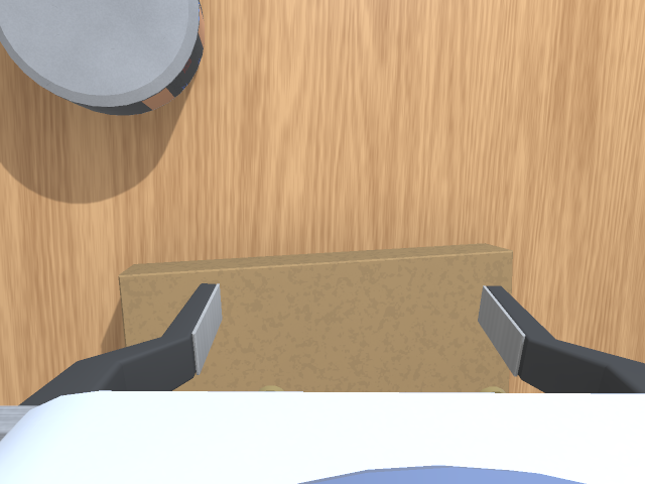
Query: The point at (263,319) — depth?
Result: approx. 219 mm
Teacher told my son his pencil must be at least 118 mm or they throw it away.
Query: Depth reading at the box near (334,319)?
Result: approx. 226 mm
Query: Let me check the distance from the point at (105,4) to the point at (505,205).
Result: approx. 231 mm
